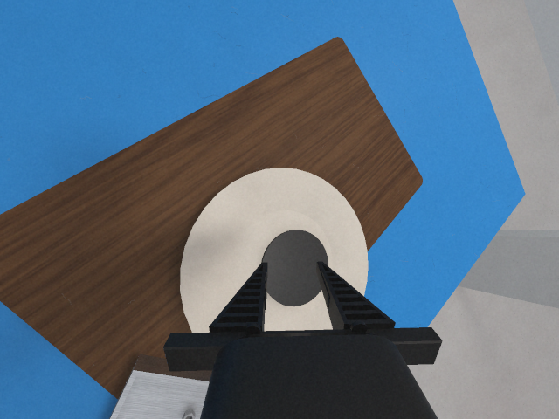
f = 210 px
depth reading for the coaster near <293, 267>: 23.9 cm
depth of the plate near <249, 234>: 22.6 cm
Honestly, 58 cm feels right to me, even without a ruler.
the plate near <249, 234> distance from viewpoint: 22.6 cm
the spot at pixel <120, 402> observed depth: 15.8 cm
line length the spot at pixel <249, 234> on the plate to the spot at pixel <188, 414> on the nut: 17 cm
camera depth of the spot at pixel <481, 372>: 160 cm
